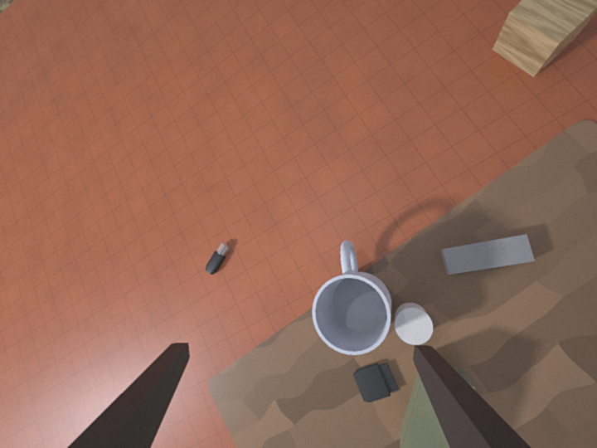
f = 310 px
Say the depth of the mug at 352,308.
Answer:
378 mm.
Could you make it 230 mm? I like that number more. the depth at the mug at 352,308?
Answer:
378 mm.
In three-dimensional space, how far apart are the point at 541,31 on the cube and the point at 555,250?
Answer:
223 mm.
